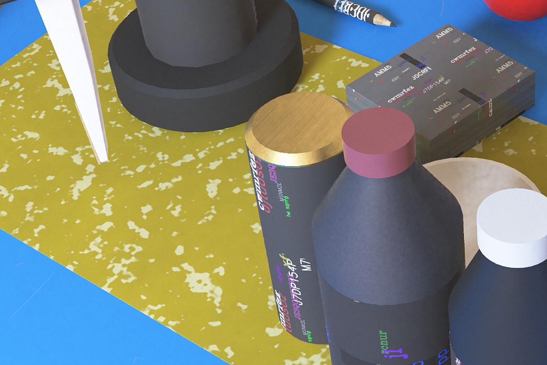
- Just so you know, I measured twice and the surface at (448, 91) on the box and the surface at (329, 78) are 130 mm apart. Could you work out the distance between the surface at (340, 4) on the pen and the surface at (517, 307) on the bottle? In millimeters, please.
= 565
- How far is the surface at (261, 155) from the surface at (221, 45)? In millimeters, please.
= 295
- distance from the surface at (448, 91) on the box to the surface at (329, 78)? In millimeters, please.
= 130
